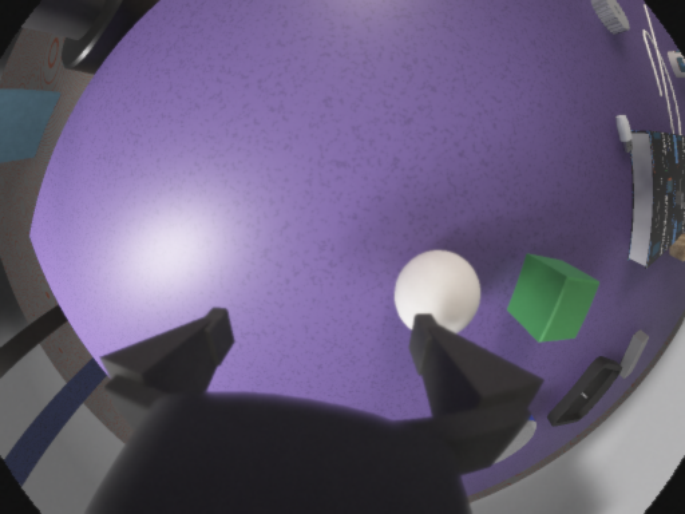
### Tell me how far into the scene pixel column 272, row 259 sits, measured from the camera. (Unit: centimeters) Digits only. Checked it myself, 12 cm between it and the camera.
12

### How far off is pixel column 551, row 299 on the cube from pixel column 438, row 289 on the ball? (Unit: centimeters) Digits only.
7

